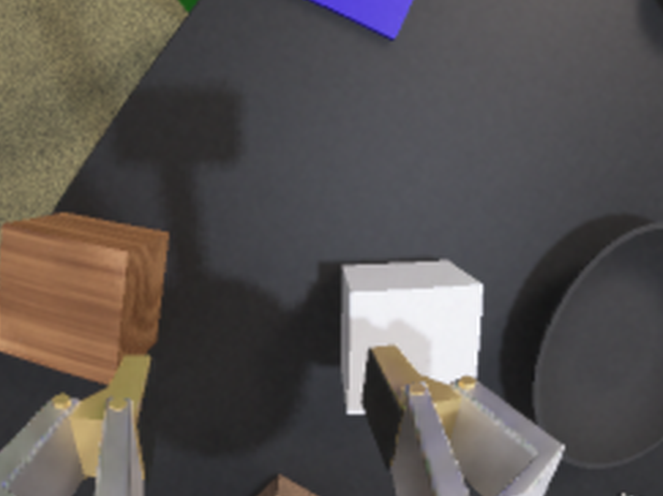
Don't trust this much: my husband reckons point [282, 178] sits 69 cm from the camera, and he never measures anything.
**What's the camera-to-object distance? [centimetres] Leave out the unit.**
22.4

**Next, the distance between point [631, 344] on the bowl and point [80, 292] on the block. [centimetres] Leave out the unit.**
27.3

